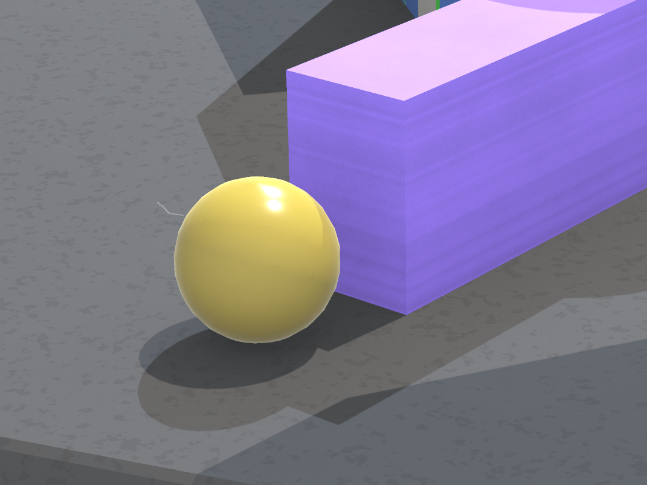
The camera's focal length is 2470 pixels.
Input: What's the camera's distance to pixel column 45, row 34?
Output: 81.6 cm.
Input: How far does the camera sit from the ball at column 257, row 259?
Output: 57 cm.
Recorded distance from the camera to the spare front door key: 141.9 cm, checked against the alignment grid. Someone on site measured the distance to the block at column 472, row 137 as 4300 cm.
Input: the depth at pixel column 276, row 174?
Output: 69.5 cm.
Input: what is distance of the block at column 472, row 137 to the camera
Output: That 4300 cm doesn't fit this picture. I'd estimate 60.9 cm.
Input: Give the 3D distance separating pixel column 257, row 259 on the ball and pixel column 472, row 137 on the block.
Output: 7.2 cm.
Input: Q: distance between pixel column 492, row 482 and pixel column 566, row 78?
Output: 14.6 cm.
